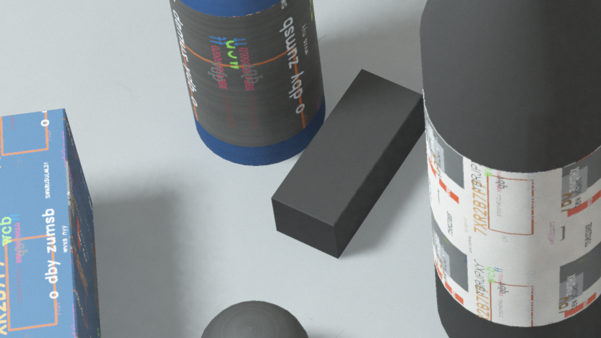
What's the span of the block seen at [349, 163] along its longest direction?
3.2 in

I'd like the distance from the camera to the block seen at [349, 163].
38.7 in

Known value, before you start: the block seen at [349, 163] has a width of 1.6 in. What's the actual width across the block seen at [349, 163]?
1.6 in

